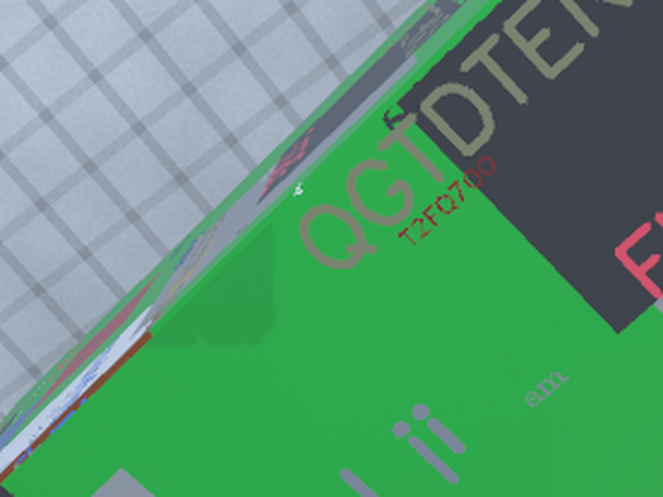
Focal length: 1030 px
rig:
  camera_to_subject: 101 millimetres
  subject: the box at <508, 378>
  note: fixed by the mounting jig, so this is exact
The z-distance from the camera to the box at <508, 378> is 101 millimetres.
